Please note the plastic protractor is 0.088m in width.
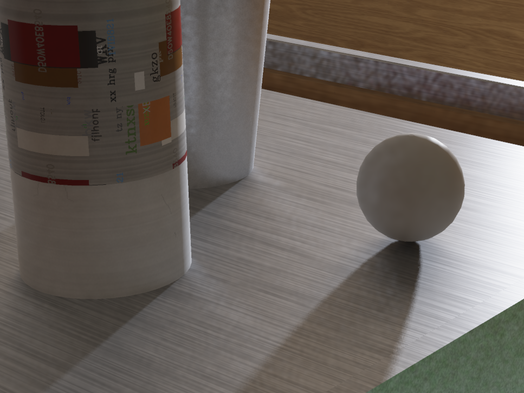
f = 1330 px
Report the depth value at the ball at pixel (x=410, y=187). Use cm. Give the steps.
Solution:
Real size ≈ 3.9 cm
Edges: (356, 187), (464, 187)
Size in the image = 464 − 356 = 108 px
Distance from the camera = focal length × real size / size in the image = 1330 × 3.9 / 108 = 48.0 cm
